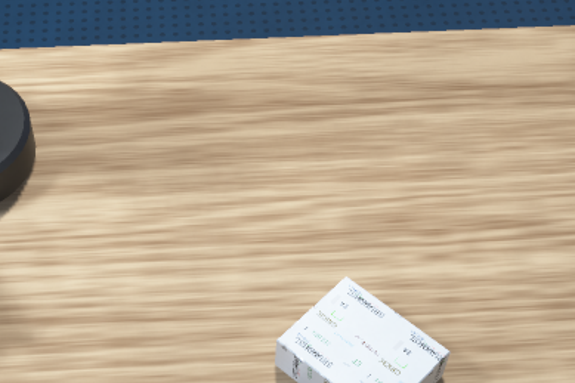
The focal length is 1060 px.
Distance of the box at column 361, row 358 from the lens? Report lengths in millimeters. 662 mm.
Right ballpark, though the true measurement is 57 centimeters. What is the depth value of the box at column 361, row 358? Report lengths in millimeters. 570 mm.
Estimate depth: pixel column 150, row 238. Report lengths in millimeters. 650 mm.
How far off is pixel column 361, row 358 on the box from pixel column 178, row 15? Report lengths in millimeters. 1121 mm.
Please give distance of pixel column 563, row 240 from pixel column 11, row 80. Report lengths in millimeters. 383 mm.
